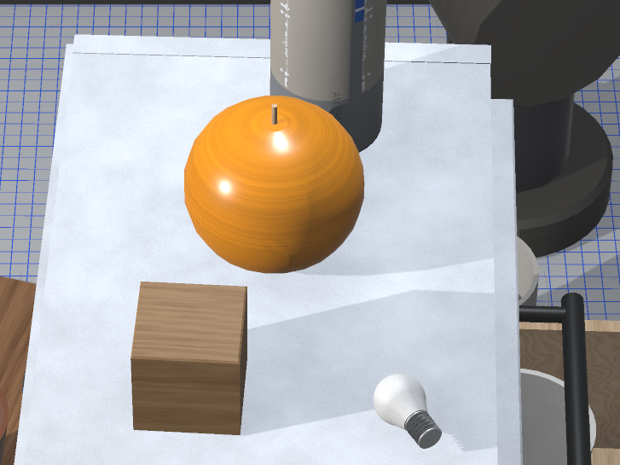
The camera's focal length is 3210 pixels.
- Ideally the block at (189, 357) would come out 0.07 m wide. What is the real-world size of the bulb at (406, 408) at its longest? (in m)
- 0.04 m
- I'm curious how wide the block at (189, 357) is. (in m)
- 0.05 m
